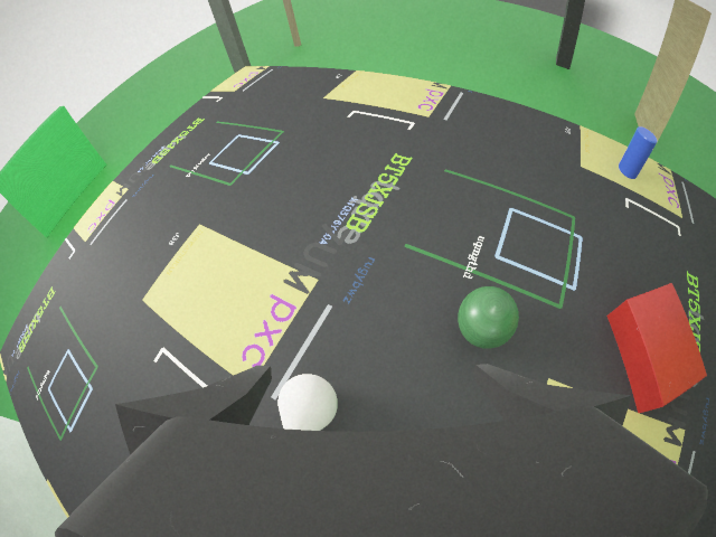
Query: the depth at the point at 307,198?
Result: 12.2 inches
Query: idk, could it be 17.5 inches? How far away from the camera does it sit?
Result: 12.2 inches
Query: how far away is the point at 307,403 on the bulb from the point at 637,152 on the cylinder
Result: 16.5 inches
